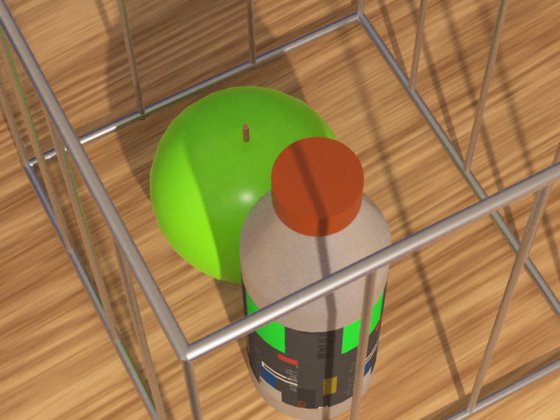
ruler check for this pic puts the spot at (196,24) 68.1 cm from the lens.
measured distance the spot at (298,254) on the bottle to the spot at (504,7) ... 12.8 cm
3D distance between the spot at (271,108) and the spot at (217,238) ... 5.7 cm
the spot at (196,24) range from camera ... 68.1 cm
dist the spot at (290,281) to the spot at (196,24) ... 23.3 cm
